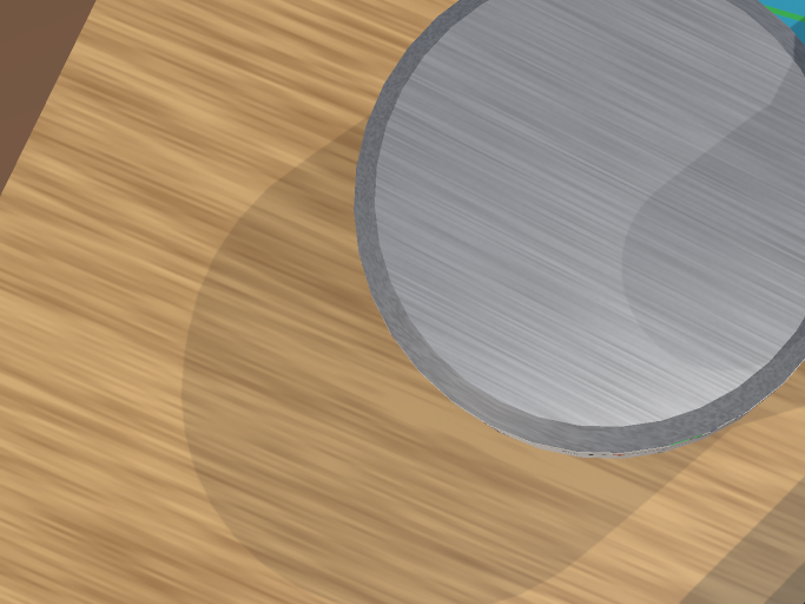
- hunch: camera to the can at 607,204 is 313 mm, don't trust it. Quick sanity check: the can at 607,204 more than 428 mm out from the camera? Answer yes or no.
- No
